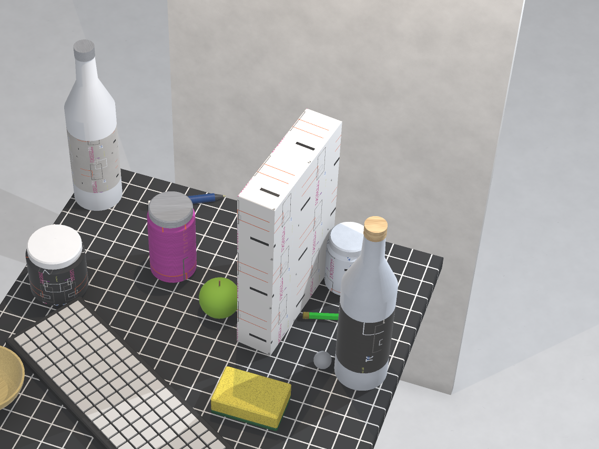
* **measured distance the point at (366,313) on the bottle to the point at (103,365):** 0.4 m
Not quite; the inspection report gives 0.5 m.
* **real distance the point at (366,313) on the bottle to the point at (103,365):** 0.5 m
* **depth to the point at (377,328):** 2.4 m
